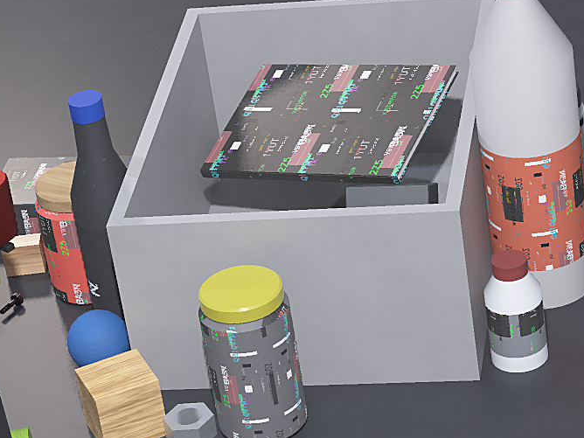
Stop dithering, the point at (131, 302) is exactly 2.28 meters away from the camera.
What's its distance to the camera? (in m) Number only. 2.28
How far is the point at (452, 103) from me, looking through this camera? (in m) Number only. 2.58
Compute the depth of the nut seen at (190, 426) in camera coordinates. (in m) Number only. 2.24
